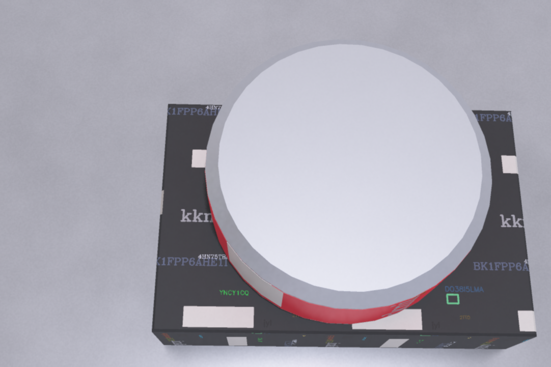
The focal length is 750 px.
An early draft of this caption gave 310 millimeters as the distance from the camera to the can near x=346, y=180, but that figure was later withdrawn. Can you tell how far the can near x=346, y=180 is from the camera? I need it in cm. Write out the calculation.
Real size ≈ 8.6 cm
Edges: (239, 274), (449, 83)
Apparent size = √((449 − 239)² + (274 − 83)²) = 284 px
Depth = focal length × real size / apparent size = 750 × 8.6 / 284 = 22.7 cm
